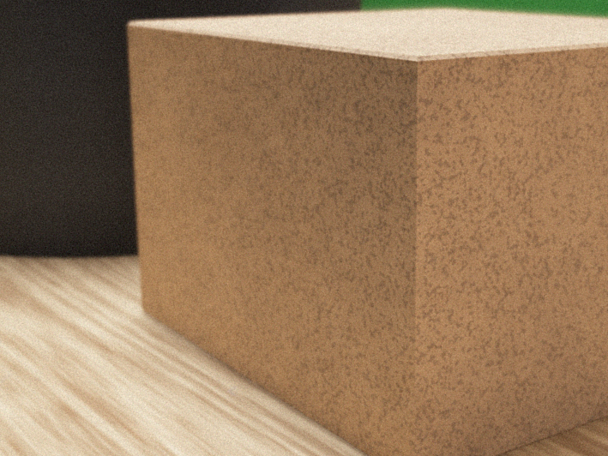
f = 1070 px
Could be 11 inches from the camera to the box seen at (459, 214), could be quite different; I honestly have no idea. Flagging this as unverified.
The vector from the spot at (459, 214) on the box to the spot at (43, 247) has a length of 8 inches.
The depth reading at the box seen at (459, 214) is 7.7 inches.
